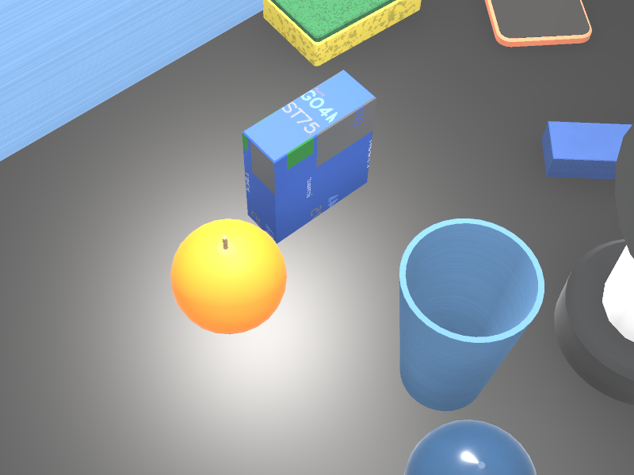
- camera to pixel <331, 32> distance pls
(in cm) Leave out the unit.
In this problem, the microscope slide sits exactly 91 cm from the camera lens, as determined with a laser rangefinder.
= 64
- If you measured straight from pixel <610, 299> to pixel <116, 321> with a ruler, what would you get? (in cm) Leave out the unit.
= 28.3
